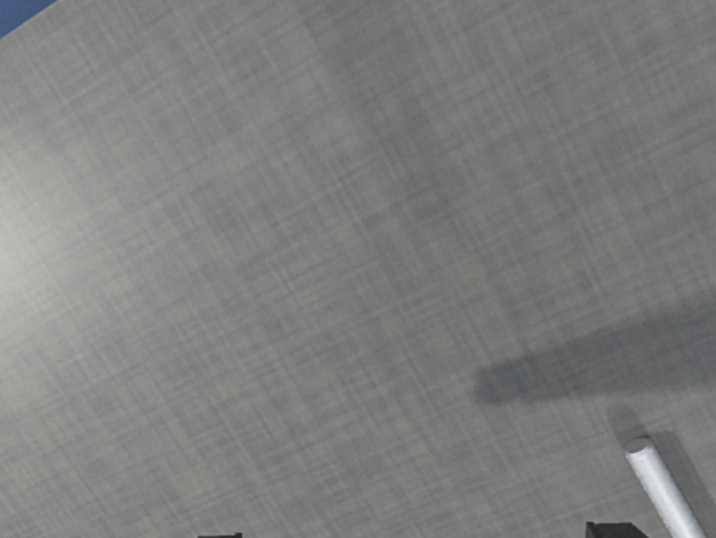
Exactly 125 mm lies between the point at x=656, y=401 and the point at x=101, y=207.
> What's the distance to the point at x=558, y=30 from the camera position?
144 mm
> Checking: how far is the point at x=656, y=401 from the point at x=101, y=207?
125 mm
